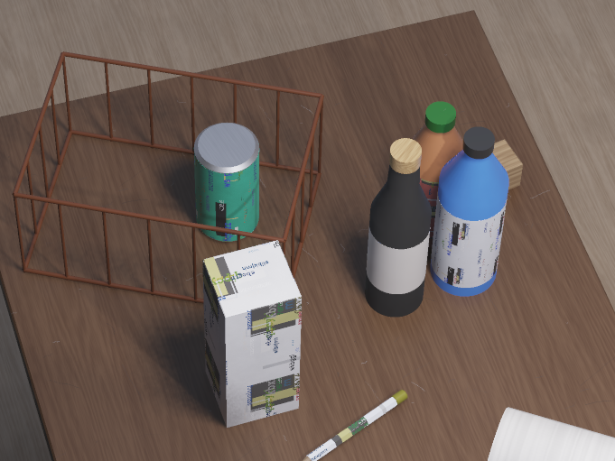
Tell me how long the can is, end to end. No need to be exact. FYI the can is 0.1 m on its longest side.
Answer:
0.1 m
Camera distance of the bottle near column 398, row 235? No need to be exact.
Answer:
2.1 m
